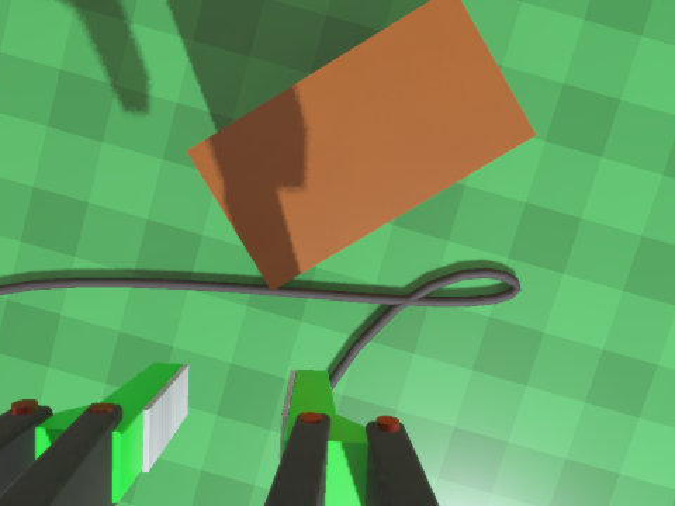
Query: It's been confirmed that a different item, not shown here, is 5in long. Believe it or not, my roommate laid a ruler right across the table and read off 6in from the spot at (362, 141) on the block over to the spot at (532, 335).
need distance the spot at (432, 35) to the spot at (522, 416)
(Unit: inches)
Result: Going straight from the spot at (432, 35) to the spot at (522, 416) covers 8in.
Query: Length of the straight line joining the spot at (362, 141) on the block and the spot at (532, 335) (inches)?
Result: The straight-line distance between the spot at (362, 141) on the block and the spot at (532, 335) is 6in.
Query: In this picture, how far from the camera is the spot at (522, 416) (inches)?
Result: Relative to the camera, the spot at (522, 416) sits at a depth of 11in.
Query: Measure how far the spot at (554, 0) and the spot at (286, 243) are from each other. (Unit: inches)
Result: The 3D distance between the spot at (554, 0) and the spot at (286, 243) comes to 7in.
